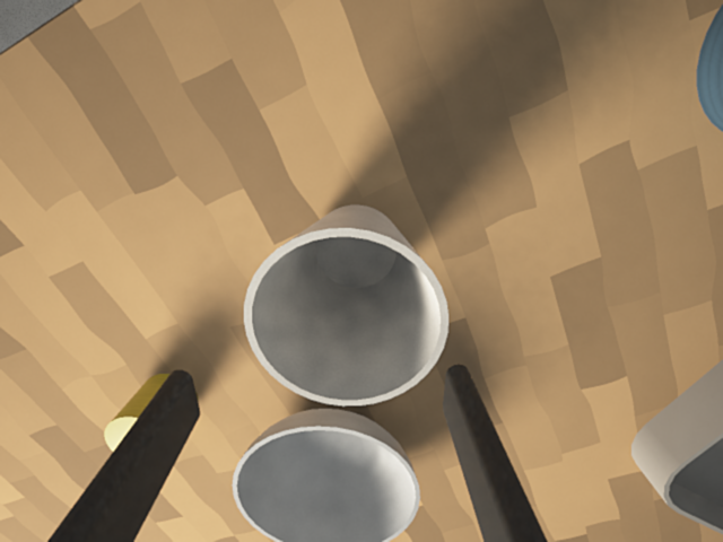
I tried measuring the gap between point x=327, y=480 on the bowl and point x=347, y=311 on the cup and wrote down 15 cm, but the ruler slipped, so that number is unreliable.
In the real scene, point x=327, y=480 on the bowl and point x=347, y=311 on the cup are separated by 17 cm, point to point.
